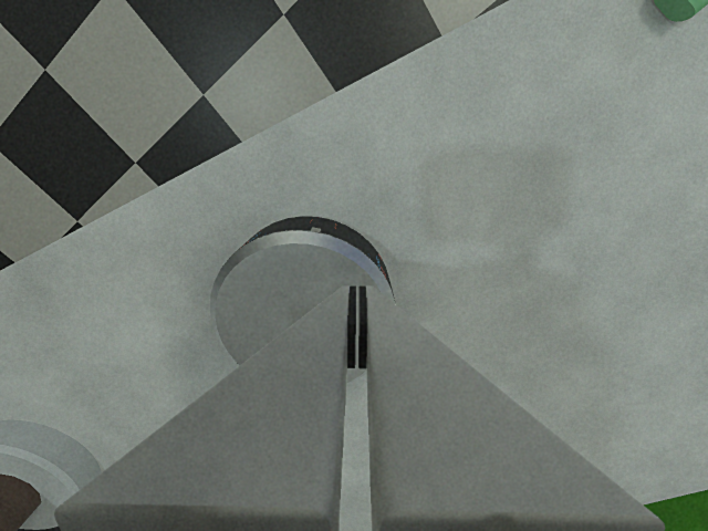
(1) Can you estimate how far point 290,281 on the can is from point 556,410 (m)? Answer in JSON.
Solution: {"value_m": 0.199}
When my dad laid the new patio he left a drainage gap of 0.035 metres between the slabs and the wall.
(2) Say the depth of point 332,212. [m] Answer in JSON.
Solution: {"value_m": 0.149}
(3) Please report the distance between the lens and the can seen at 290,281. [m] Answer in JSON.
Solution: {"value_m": 0.125}
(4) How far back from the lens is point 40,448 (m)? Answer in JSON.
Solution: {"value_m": 0.196}
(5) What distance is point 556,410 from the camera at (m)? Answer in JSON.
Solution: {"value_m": 0.199}
